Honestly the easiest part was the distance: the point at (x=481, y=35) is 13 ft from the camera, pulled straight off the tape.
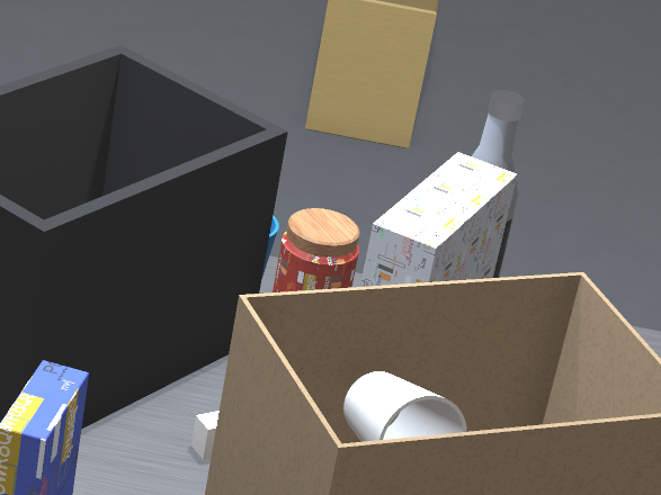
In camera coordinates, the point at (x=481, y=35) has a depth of 13 ft.
